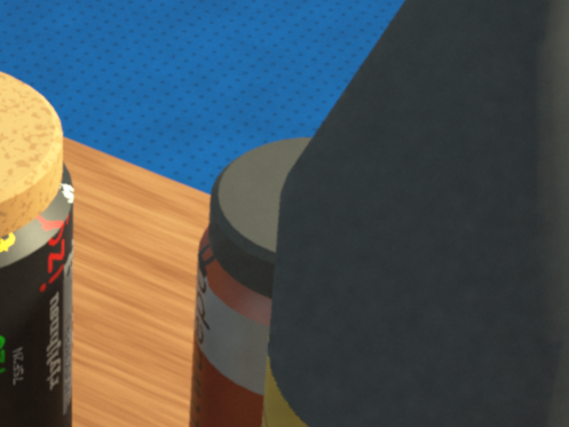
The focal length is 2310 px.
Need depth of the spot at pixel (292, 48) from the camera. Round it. I'd say 249 centimeters.
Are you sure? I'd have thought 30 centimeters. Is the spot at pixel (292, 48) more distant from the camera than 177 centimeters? yes
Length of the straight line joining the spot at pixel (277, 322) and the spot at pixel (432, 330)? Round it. My estimate is 4 centimeters.
